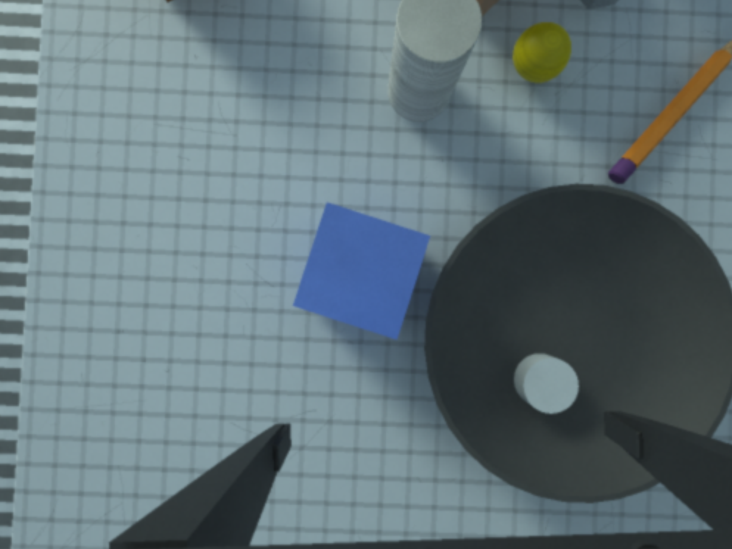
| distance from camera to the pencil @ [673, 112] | 0.24 m. |
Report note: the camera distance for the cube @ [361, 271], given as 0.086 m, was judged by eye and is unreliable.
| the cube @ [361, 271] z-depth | 0.2 m. |
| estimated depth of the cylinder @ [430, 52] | 0.181 m. |
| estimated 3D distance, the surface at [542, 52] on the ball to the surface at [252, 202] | 0.163 m. |
